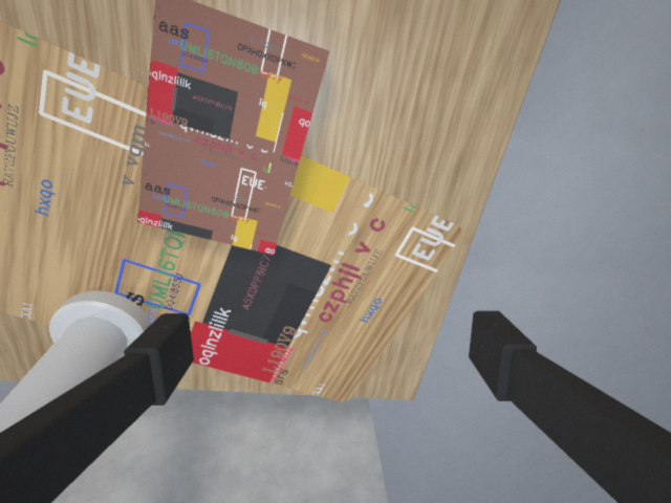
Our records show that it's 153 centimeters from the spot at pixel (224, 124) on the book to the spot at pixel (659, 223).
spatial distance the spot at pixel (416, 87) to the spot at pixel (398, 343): 26 centimeters
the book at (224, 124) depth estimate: 27 centimeters
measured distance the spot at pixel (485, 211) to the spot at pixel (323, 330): 95 centimeters
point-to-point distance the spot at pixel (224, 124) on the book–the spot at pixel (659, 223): 153 centimeters
